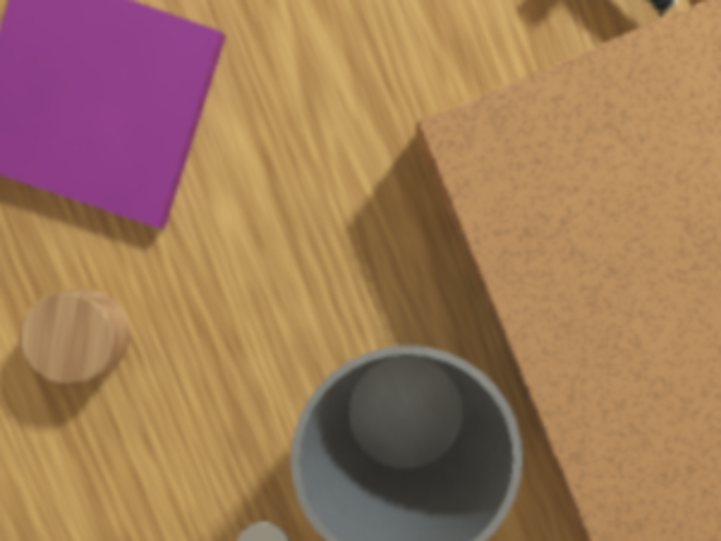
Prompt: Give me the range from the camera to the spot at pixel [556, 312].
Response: roughly 11.9 inches

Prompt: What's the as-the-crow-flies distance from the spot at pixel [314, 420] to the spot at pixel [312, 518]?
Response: roughly 1.3 inches

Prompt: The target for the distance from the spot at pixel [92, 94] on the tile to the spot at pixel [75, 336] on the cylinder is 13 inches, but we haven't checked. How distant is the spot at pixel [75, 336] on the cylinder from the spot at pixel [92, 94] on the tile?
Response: roughly 3.9 inches

